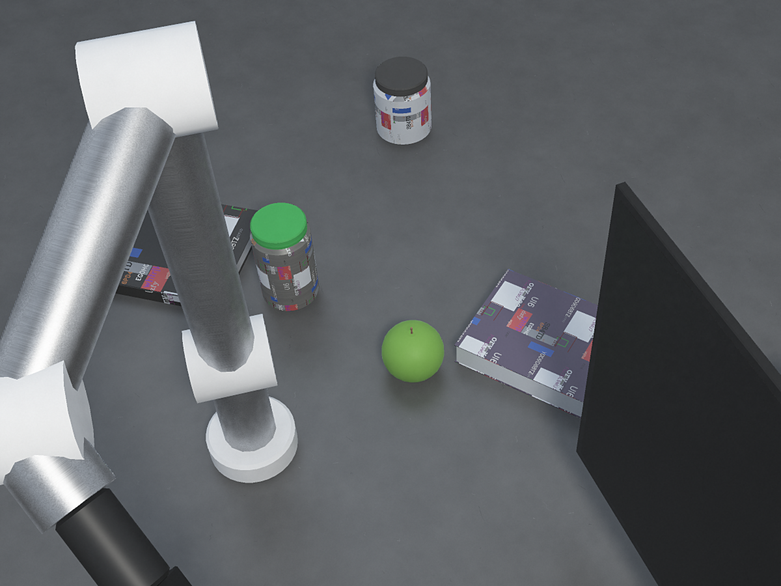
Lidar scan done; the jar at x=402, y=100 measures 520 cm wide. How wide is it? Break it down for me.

520 cm can't be right, so I'll go by the picture.
Depth ≈ 151.5 cm
Edge pixels: (375, 102), (430, 98)
Apparent size = √((430 − 375)² + (102 − 98)²) = 55 px
Focal length ≈ 1070 px
Physical size = depth × apparent size / focal length = 151.5 × 55 / 1070 = 7.8 cm
